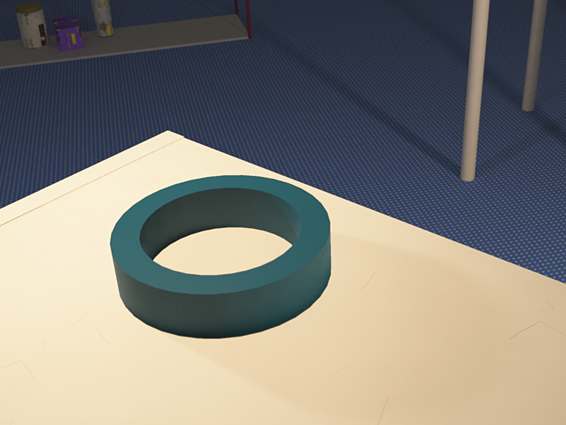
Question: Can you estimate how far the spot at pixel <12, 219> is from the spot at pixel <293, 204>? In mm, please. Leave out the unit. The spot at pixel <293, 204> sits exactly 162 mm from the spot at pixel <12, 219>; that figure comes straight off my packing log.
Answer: 162

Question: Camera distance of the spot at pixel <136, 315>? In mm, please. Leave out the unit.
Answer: 358

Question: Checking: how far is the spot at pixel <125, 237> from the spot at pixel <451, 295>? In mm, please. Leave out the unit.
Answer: 152

